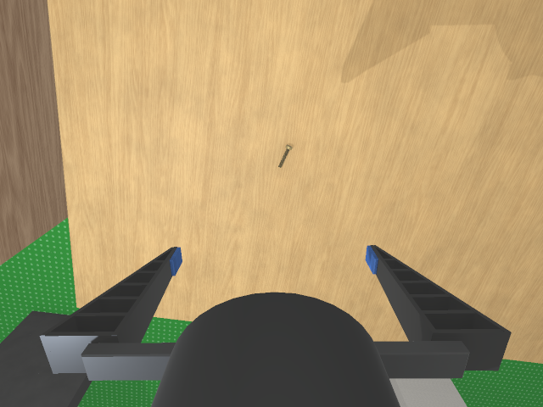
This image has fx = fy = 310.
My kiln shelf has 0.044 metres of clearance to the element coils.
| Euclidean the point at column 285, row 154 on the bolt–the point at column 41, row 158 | 0.594 metres. |
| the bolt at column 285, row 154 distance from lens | 0.424 metres. |
